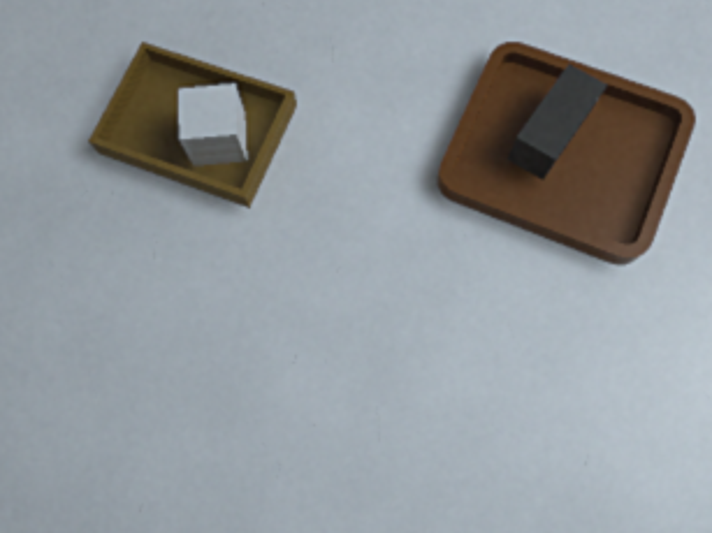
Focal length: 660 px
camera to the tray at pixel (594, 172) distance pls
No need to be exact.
0.38 m or so.
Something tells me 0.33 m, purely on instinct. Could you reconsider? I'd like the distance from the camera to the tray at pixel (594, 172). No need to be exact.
Depth: 0.38 m.
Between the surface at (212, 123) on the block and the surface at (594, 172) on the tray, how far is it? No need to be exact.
About 0.22 m apart.
